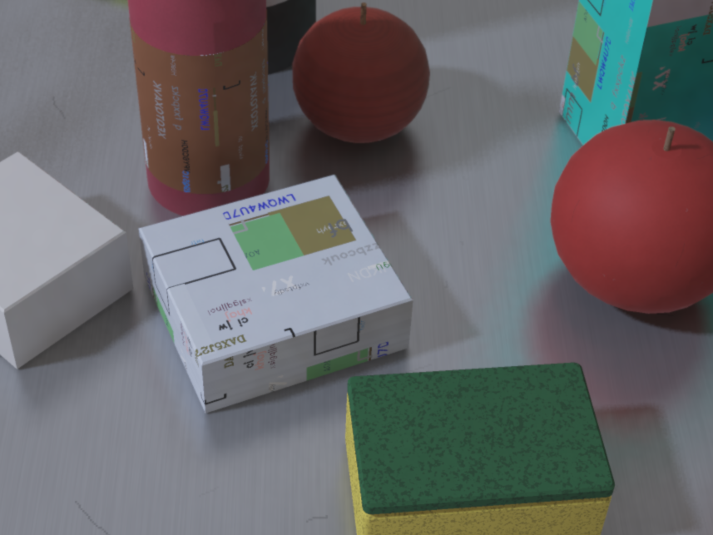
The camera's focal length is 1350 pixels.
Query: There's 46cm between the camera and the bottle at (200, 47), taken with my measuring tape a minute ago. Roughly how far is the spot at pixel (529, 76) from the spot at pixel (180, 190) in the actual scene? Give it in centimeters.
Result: 16.9 cm.
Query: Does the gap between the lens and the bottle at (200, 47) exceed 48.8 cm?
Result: No.
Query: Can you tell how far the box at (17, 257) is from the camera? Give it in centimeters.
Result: 46.1 cm.
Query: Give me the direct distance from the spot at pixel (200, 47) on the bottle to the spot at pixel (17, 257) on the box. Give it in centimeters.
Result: 9.5 cm.
